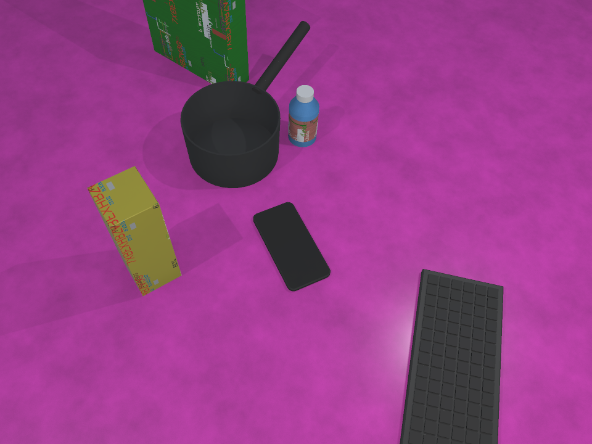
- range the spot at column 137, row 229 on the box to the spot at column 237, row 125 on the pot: 39.3 cm
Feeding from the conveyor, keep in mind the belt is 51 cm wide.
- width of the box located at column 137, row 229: 6.9 cm
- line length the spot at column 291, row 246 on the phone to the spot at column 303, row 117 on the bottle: 23.1 cm
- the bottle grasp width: 5.1 cm
